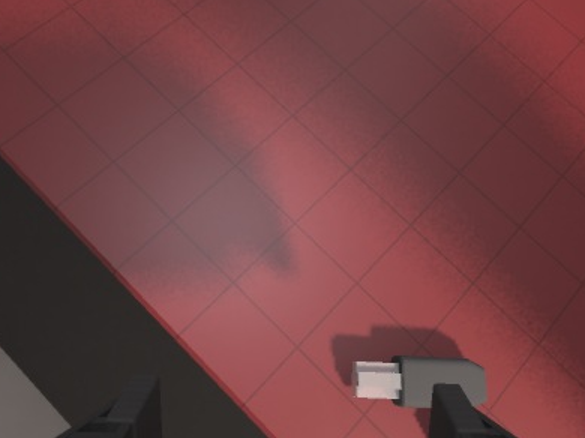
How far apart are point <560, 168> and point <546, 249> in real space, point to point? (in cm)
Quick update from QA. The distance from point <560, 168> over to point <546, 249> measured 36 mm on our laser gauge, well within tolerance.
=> 3.6
